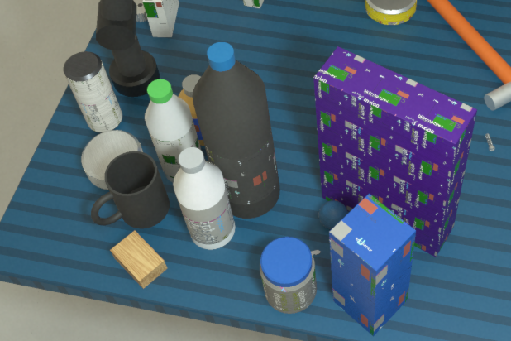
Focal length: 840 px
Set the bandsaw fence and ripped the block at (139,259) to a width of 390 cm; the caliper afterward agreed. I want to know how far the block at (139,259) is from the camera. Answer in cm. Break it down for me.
390 cm can't be right, so I'll go by the picture.
Physical size: about 4.2 cm
Opposite edges: (127, 270), (151, 247)
Apparent size = sqrt((151 - 127)^2 + (270 - 247)^2) = 33 px
Depth = focal length * physical size / apparent size = 840 * 4.2 / 33 = 106.9 cm
